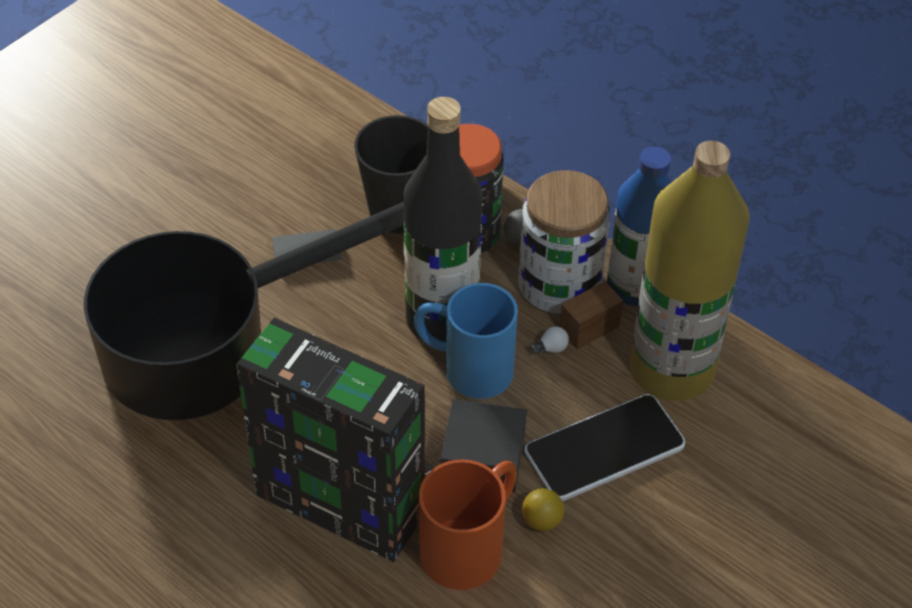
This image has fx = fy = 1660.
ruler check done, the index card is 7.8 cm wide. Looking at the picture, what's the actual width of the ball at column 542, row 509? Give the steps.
Depth ≈ 154.9 cm
Endpoints: (528, 523), (557, 495)
Span in pixels = √((557 − 528)² + (523 − 495)²) = 40 px
Real span = depth × span in pixels / focal length = 154.9 × 40 / 1660 = 3.7 cm
